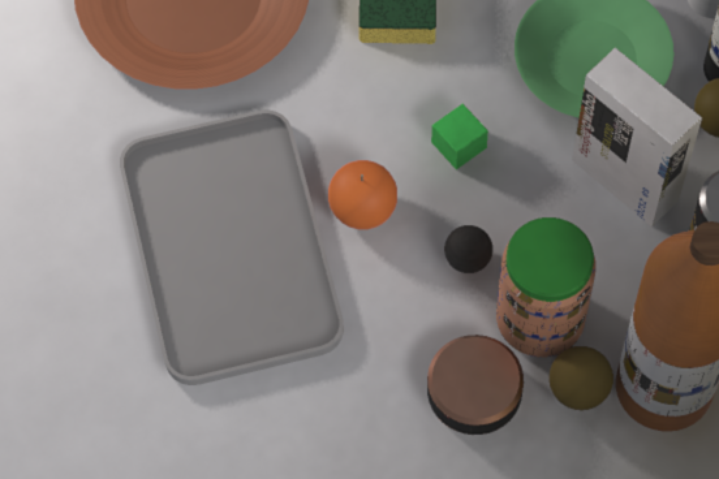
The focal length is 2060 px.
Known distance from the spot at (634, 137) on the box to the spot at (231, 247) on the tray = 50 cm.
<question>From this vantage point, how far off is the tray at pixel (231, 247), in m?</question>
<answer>2.47 metres</answer>
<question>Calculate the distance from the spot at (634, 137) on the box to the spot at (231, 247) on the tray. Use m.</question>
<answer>0.5 metres</answer>
